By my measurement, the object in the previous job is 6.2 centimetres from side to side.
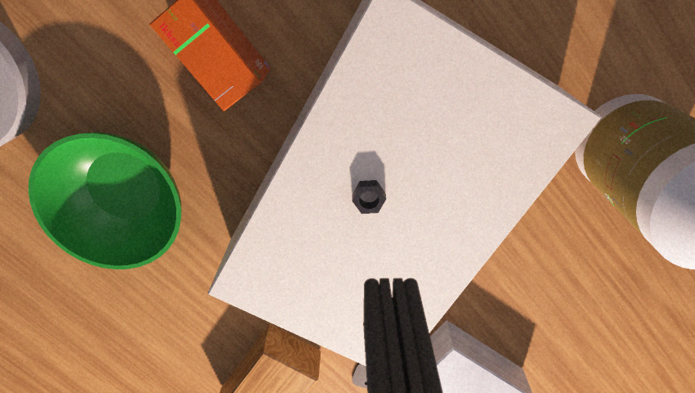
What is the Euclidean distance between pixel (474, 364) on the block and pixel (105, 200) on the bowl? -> 28.6 centimetres.
